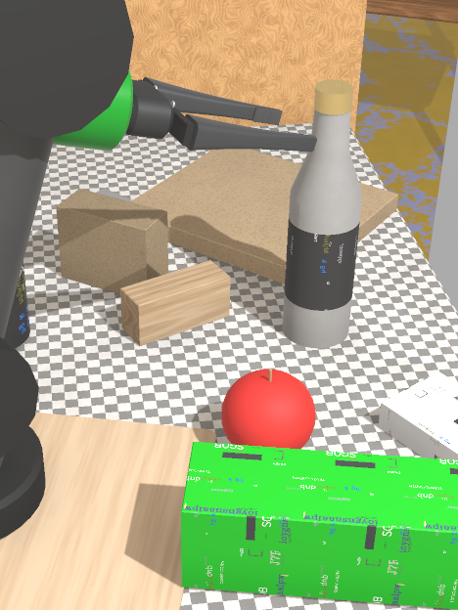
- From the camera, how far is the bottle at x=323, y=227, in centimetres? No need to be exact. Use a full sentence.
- The camera is separated from the bottle at x=323, y=227 by 94 cm.
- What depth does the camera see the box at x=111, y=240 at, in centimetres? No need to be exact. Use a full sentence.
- The camera sees the box at x=111, y=240 at a depth of 105 cm.
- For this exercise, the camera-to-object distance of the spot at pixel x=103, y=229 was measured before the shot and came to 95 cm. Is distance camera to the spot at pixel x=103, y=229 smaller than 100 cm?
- yes
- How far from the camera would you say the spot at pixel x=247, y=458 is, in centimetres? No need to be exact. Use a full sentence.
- The distance between the lens and the spot at pixel x=247, y=458 is 70 cm.
